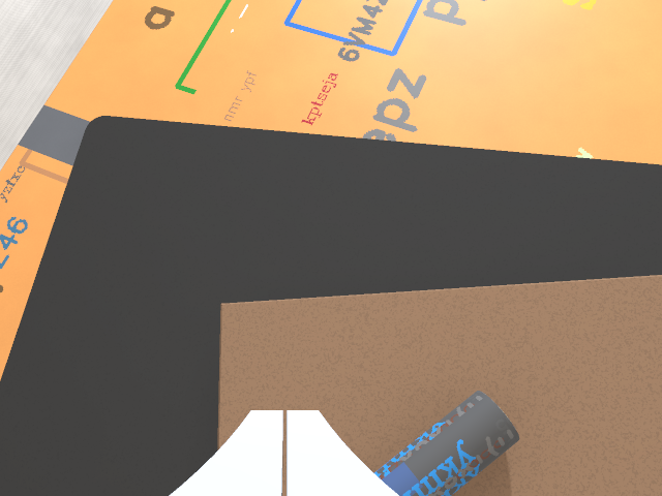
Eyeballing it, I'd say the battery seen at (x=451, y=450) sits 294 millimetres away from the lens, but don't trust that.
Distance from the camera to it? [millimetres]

227

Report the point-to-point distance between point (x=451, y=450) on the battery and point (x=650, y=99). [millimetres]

248

